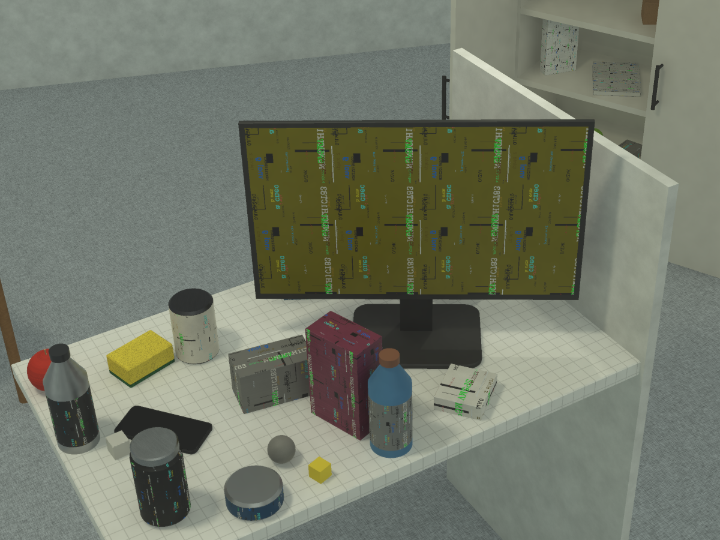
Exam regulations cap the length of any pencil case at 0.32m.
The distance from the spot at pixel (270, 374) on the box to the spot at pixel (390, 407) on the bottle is 0.23m.
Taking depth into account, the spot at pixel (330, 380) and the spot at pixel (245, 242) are 1.89m apart.
